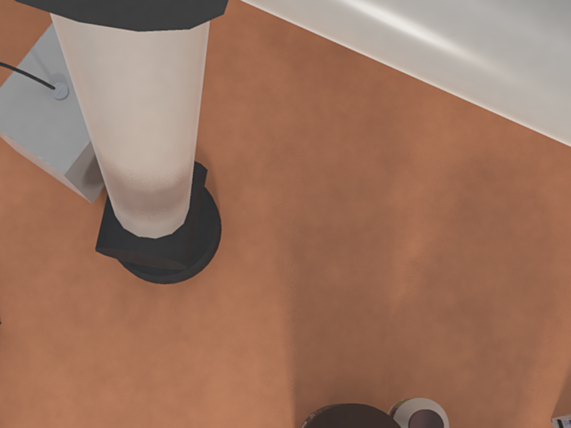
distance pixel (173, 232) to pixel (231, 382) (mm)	189
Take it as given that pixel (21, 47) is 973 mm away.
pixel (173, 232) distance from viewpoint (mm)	793
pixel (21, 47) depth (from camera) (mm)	973
